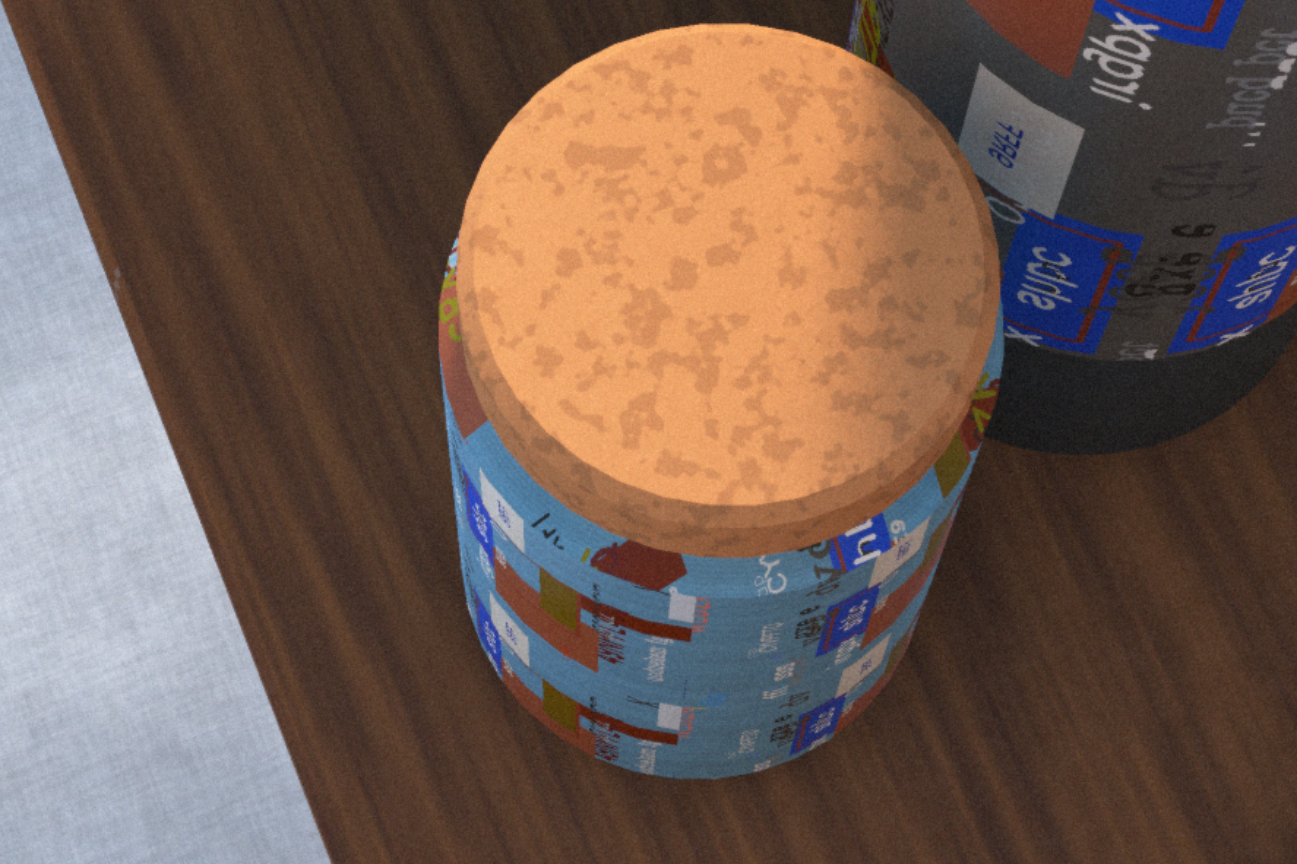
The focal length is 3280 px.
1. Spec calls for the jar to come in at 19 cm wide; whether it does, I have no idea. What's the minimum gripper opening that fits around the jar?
6 cm, roughly.
